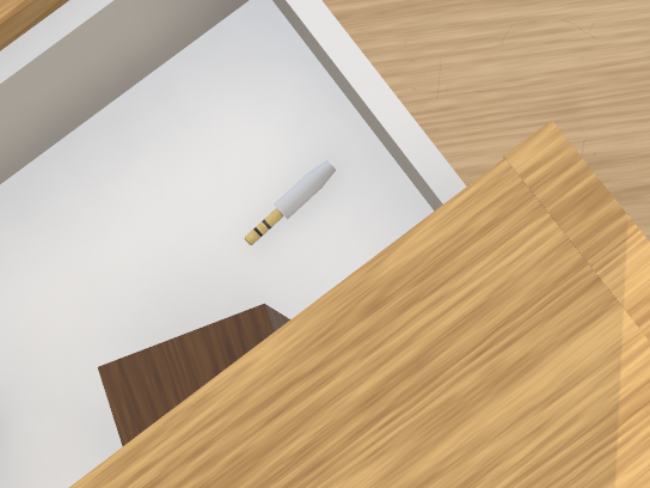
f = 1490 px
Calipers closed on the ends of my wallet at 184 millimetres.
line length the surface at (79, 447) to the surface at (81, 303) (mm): 45
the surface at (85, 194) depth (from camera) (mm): 481
